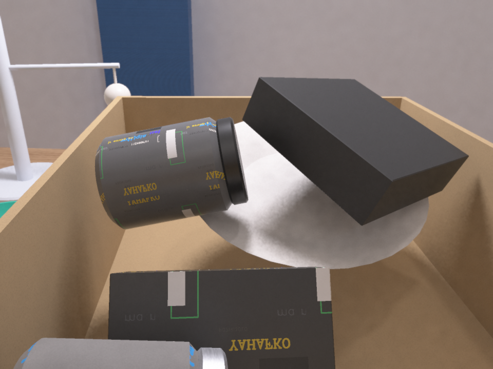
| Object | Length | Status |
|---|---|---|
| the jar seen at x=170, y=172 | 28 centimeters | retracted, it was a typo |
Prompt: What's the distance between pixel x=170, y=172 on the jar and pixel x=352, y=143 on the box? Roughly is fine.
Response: Somewhere around 15 centimeters.

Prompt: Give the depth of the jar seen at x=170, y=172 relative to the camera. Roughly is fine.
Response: It's about 34 centimeters away.

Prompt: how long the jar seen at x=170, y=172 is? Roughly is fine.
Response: It's about 12 centimeters long.

